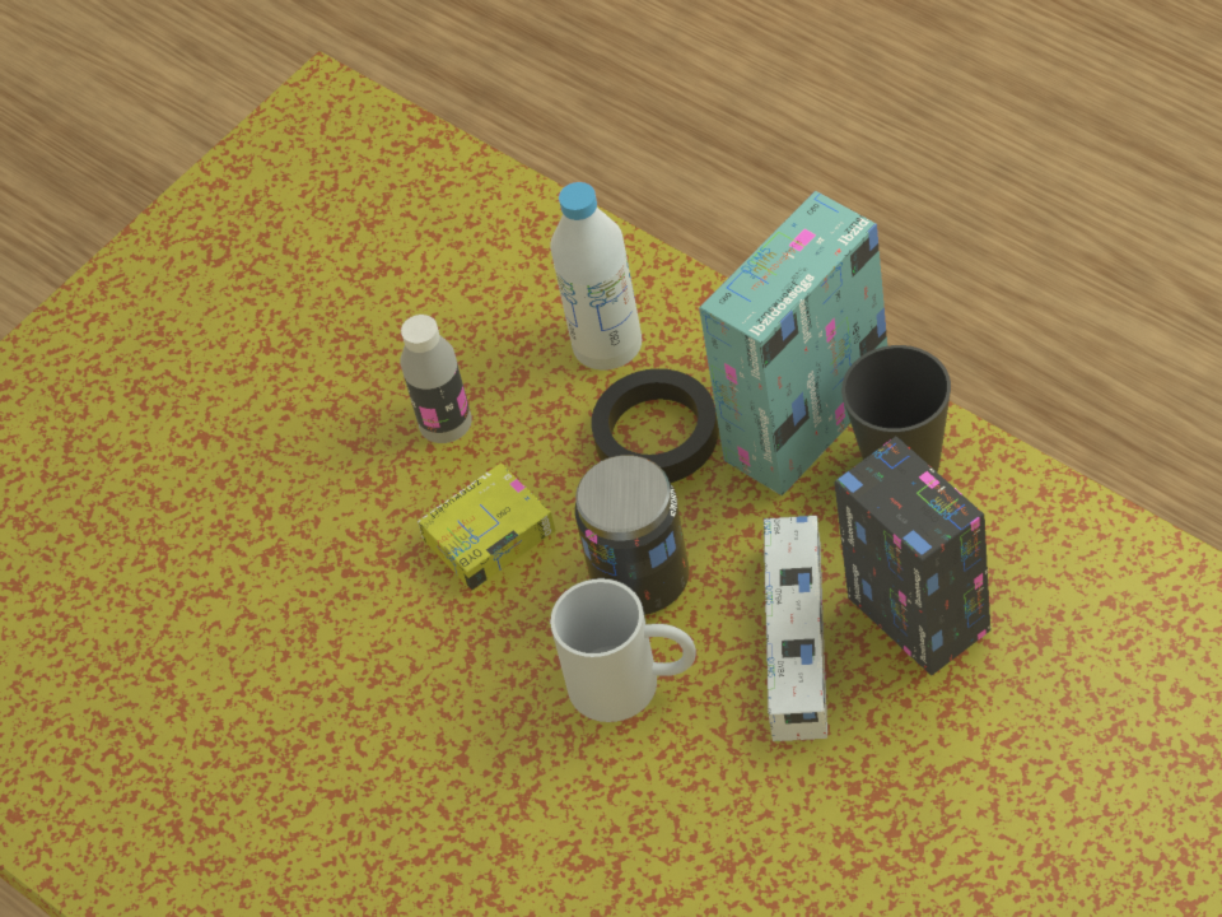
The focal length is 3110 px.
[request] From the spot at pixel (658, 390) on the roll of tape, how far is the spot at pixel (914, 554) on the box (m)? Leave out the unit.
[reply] 0.39
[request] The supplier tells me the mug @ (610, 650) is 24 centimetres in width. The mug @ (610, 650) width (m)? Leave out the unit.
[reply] 0.24
